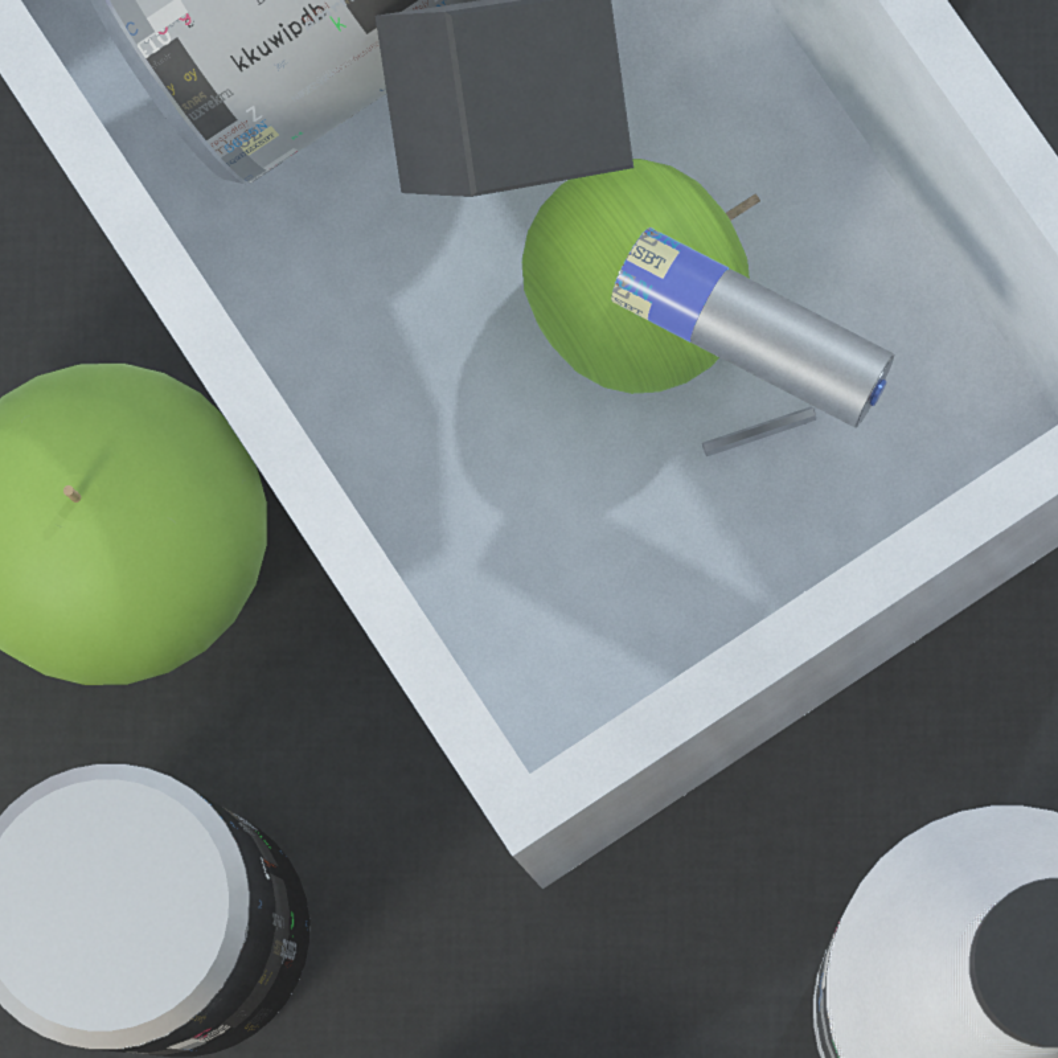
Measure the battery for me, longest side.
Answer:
7.1 cm
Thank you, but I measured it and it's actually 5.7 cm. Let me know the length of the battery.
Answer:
5.7 cm
